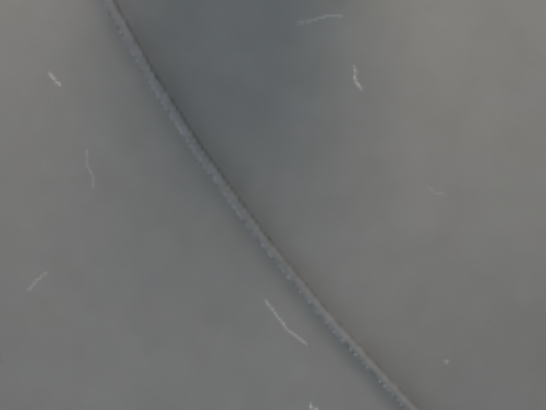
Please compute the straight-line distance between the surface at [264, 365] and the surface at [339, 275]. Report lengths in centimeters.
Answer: 5.7 centimeters
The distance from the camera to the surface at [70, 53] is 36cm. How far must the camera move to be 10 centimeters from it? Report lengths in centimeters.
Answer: 26 centimeters
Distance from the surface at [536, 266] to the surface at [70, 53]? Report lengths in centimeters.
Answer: 20.2 centimeters
